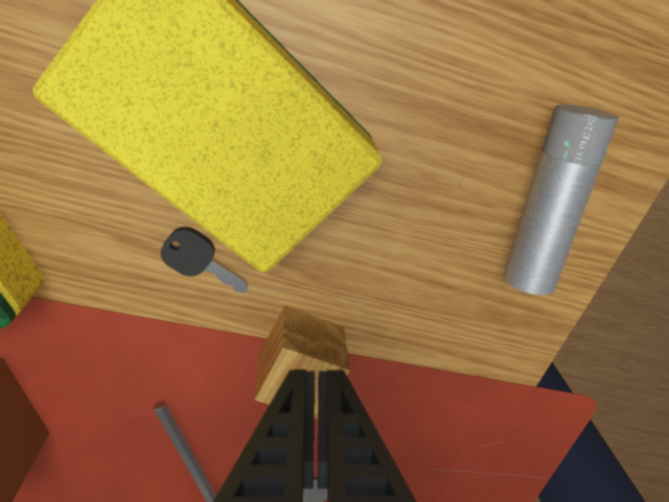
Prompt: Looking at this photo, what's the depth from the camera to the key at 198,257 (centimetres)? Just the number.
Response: 20.4

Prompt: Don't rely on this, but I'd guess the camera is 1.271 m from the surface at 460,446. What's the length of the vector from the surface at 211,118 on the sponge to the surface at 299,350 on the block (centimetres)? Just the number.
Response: 9.3

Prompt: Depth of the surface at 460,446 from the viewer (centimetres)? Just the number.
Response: 27

